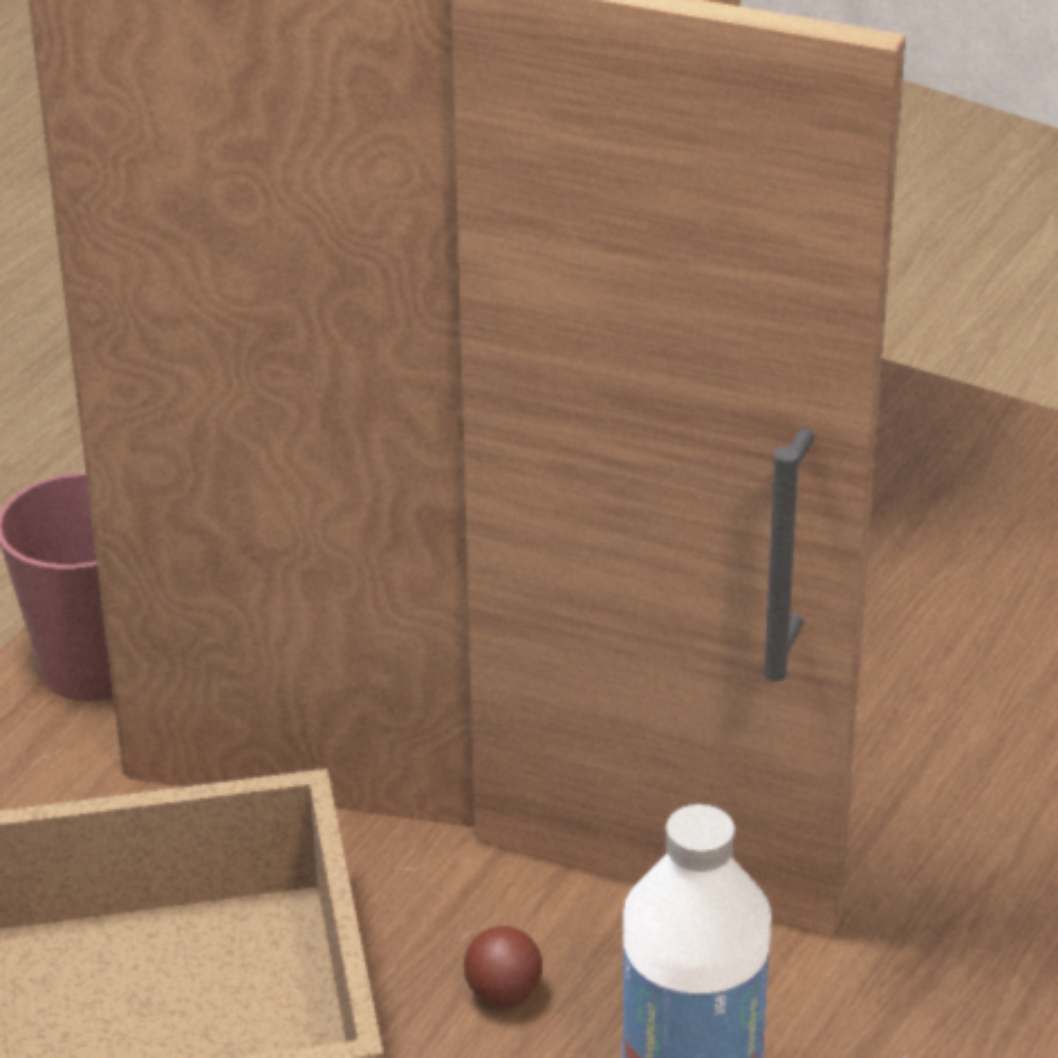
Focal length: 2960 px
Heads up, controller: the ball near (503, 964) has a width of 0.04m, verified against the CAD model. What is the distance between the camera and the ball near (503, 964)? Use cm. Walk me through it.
Actual size = 4.0 cm (from the question)
Edge pixels: (465, 966), (541, 966)
Size in the image = 541 - 465 = 76 px
Depth = focal length * actual size / size in the image = 2960 * 4.0 / 76 = 155.8 cm
